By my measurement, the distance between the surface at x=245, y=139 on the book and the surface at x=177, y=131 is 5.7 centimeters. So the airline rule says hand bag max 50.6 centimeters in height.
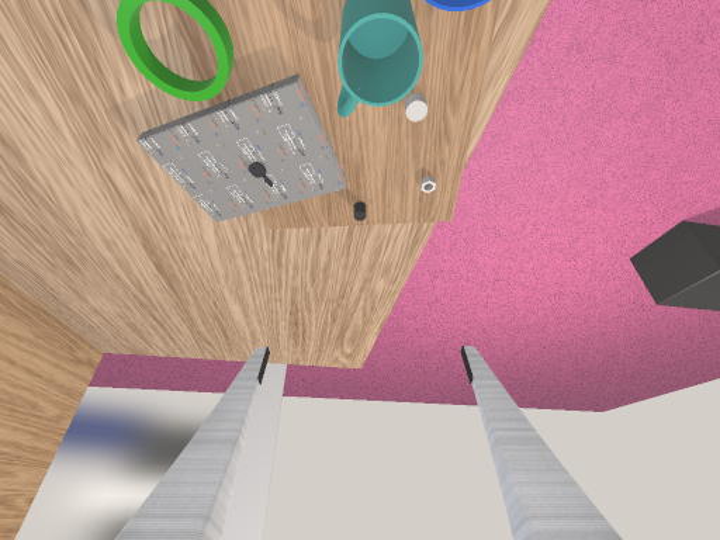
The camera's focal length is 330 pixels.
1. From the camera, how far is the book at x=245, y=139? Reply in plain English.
The depth is 29 centimeters.
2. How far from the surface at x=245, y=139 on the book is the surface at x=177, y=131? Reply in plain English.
Straight line: 5.7 centimeters.
